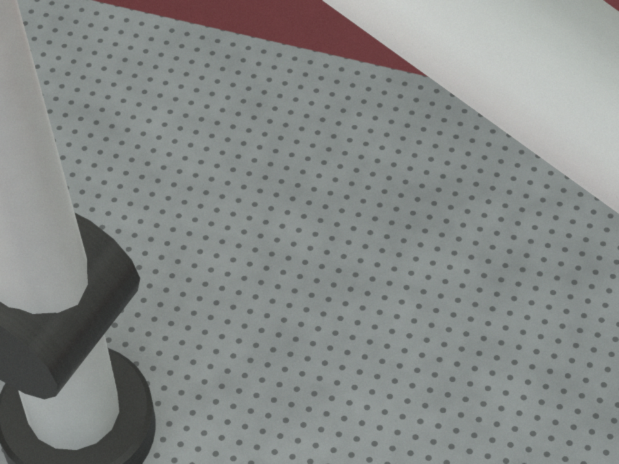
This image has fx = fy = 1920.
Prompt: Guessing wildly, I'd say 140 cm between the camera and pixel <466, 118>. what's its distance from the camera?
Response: 162 cm

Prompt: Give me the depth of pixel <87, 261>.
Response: 128 cm

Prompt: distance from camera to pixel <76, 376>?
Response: 133 cm

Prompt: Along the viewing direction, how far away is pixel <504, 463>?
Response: 144 cm

